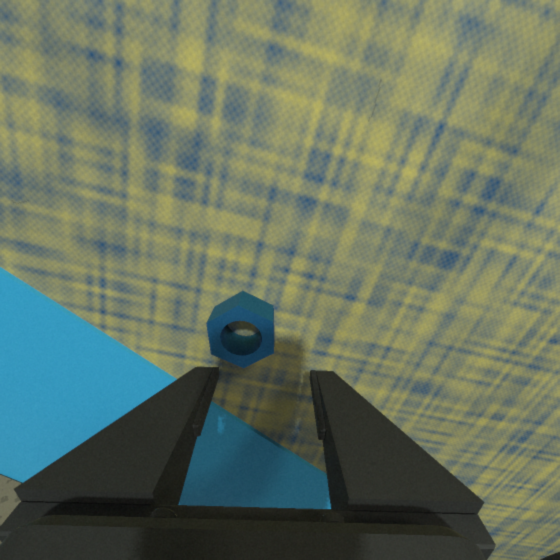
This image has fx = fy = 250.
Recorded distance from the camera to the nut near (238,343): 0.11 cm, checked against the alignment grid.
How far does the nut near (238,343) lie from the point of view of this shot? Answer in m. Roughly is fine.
It looks closer to 0.11 meters, so I'd double-check that 0.11 cm.
